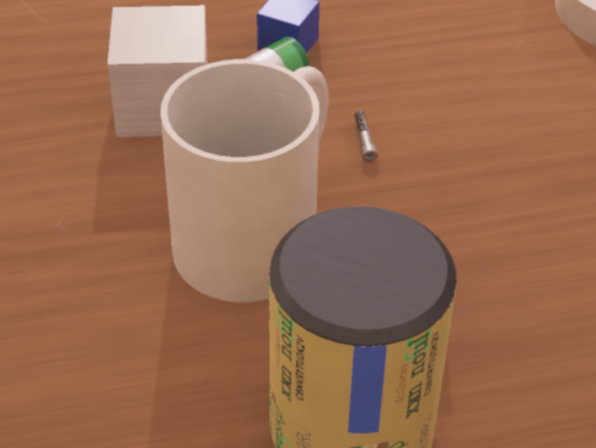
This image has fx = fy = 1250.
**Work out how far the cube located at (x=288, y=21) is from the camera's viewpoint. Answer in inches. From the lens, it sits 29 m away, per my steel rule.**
Roughly 29.3 inches. The 29 m figure must have the wrong number or unit.

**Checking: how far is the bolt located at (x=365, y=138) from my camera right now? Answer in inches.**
Looks like 27.6 inches.

